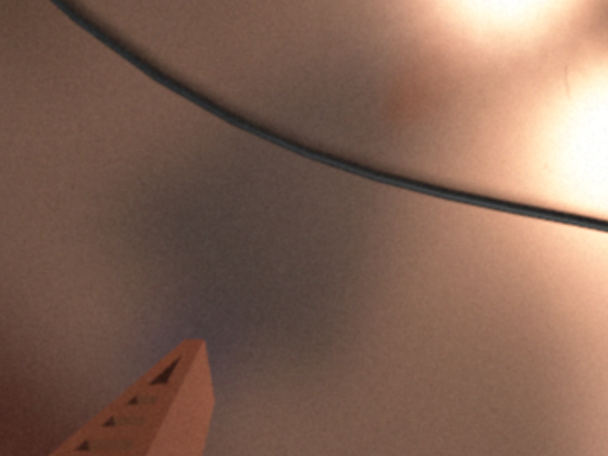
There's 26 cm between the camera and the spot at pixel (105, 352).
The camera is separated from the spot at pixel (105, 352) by 26 cm.
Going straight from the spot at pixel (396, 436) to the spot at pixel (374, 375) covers 3 cm.
